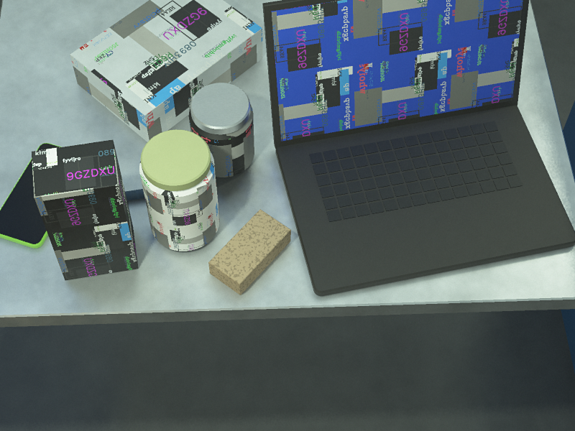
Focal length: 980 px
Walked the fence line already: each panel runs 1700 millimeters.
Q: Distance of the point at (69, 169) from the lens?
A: 1084 millimeters
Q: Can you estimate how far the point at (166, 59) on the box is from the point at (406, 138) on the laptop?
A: 345 millimeters
